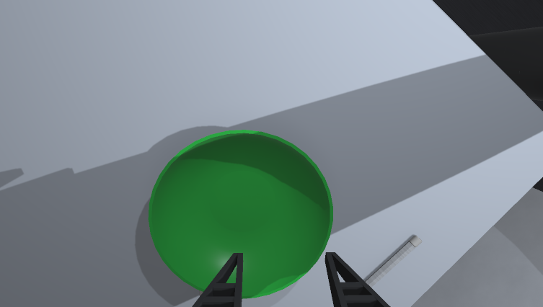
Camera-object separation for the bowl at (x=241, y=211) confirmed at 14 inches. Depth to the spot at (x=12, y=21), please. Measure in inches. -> approx. 11.5 inches
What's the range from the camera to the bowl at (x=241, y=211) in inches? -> 14 inches
